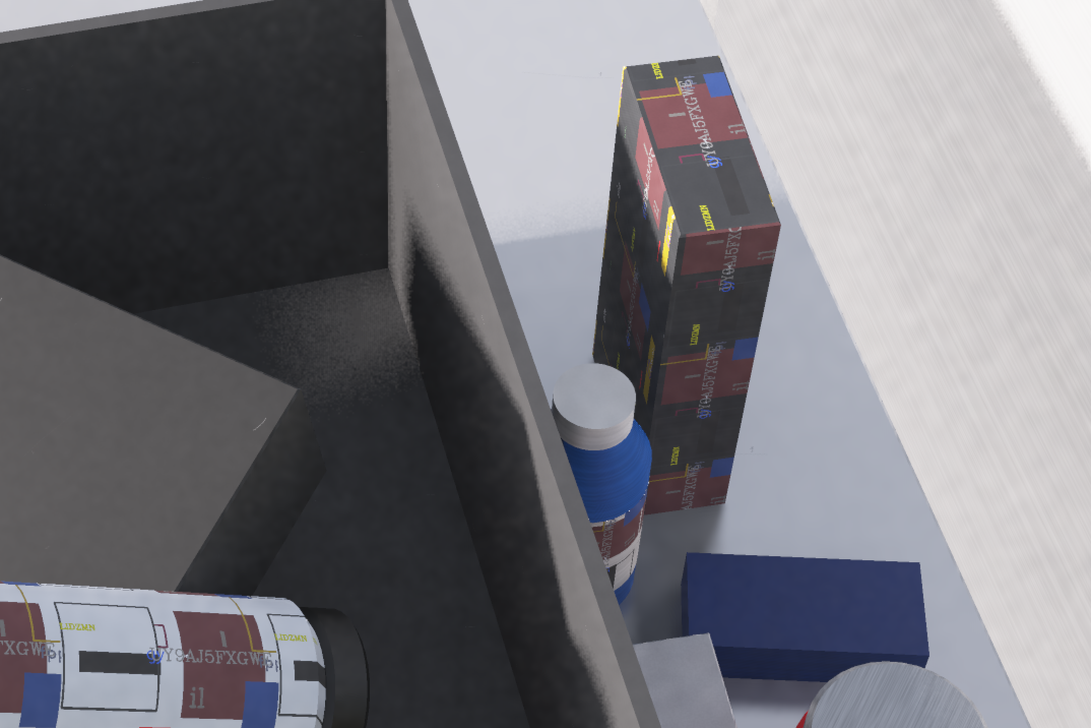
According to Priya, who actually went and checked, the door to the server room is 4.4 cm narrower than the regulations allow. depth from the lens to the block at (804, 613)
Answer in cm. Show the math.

True span ~ 4.8 cm
Edges: (802, 681), (807, 557)
Apparent span = sqrt((807 - 802)**2 + (681 - 557)**2) = 124 px
Focal length ~ 2190 px
Depth = focal length * true span / apparent span = 2190 * 4.8 / 124 = 84.8 cm
